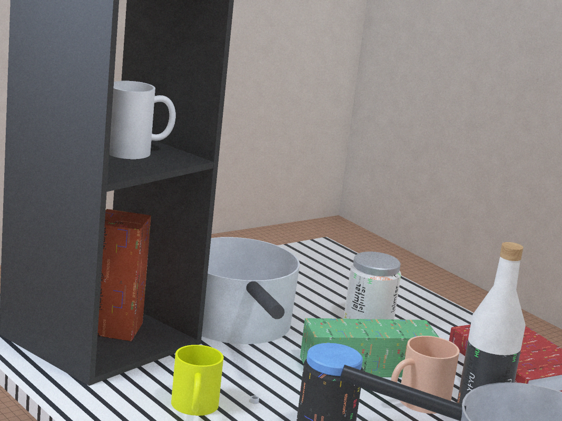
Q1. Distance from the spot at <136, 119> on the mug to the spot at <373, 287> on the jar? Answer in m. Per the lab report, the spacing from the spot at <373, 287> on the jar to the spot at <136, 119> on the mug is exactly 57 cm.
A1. I get 0.57 metres.

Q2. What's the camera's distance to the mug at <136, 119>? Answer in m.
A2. It's 1.98 metres away.

